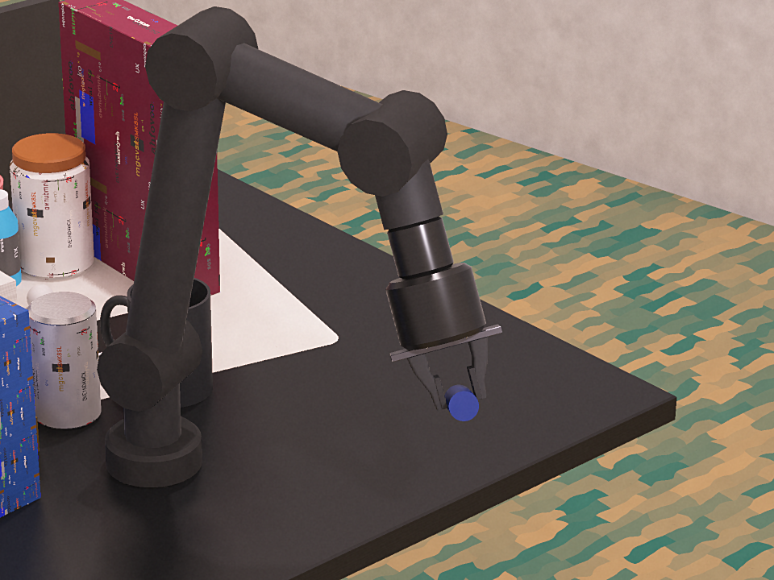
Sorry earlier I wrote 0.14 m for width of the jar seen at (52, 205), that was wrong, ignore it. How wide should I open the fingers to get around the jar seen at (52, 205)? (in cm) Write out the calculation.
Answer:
Distance from the camera ≈ 249.8 cm
Endpoints: (13, 209), (90, 203)
Apparent size = √((90 − 13)² + (209 − 203)²) = 77 px
Focal length ≈ 2300 px
Actual size = distance from the camera × apparent size / focal length = 249.8 × 77 / 2300 = 8.4 cm
